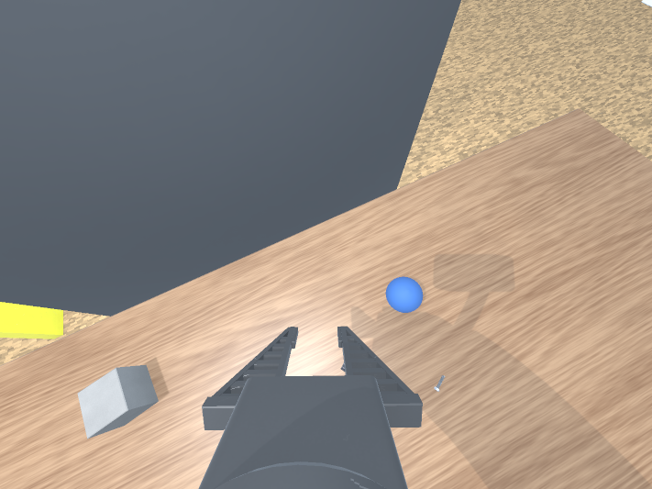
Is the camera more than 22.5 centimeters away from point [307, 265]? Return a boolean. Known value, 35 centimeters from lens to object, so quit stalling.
True
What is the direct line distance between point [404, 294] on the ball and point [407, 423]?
I get 18.2 centimeters.
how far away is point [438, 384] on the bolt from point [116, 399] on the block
It comes to 35.6 centimeters.
